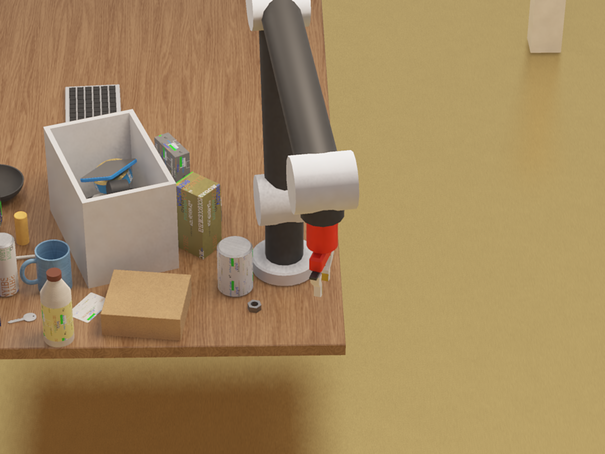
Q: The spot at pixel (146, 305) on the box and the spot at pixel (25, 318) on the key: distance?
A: approx. 0.8 ft
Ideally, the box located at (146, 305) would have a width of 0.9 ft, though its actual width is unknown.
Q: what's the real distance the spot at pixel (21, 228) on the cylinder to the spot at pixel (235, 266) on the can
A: approx. 1.6 ft
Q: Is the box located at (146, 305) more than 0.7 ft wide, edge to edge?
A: no
